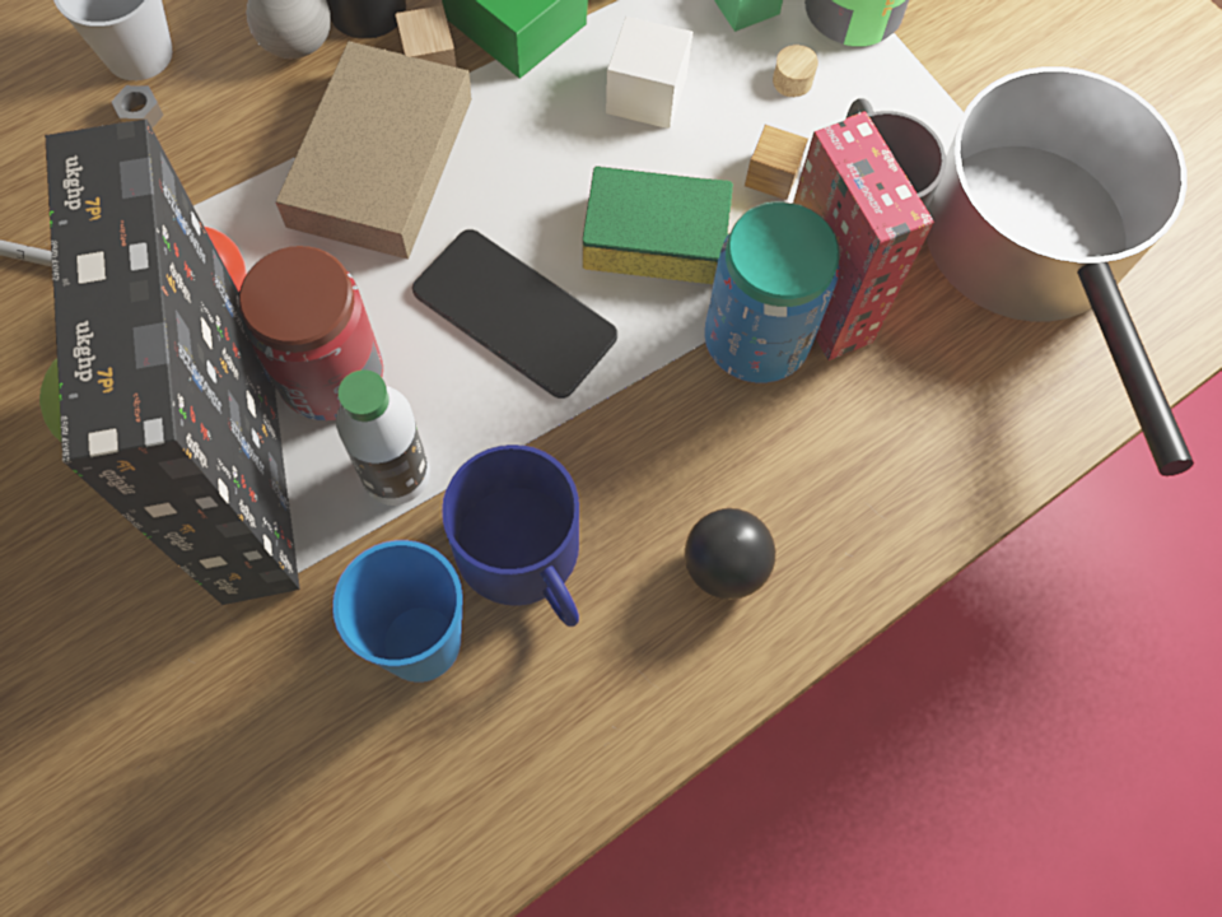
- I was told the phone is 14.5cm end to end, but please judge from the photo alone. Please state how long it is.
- Around 15.5cm long.
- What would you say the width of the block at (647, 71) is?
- That'd be about 6.1cm.
